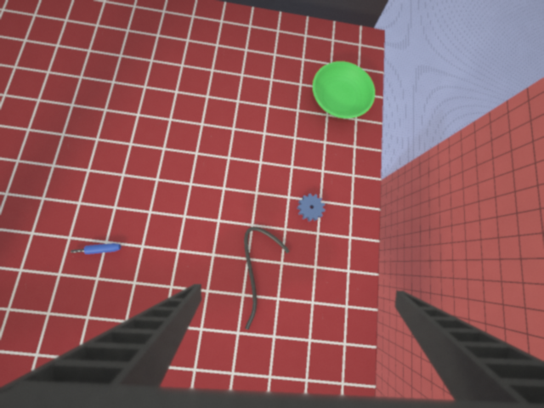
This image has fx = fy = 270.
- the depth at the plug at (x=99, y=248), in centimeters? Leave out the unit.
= 34.7
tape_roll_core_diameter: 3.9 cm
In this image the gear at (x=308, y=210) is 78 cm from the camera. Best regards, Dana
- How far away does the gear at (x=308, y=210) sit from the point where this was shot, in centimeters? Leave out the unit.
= 78
